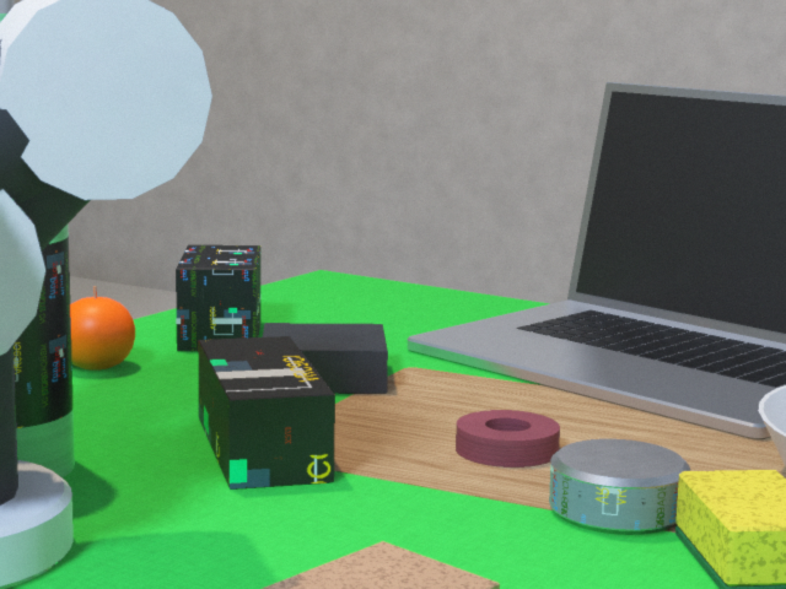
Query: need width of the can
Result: Approx. 7.6 cm.
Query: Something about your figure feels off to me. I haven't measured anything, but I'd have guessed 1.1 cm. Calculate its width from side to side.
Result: Approx. 7.6 cm.
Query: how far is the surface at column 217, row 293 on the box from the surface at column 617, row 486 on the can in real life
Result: Approx. 50.7 cm.
